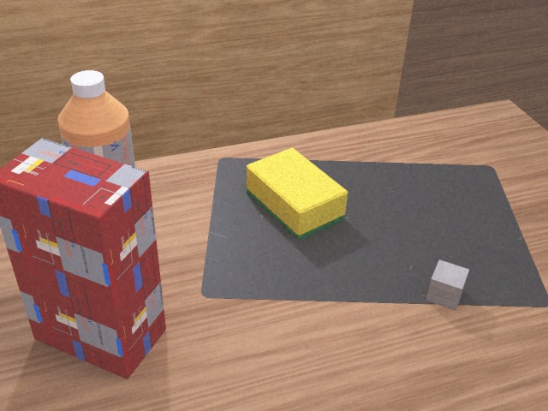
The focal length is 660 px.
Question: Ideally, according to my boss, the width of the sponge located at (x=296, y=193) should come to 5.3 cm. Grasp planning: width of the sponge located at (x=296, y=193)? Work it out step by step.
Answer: Depth ≈ 68.3 cm
Edges: (272, 217), (317, 168)
Apparent size = √((317 - 272)² + (217 - 168)²) = 67 px
Real size = depth × apparent size / focal length = 68.3 × 67 / 660 = 6.9 cm
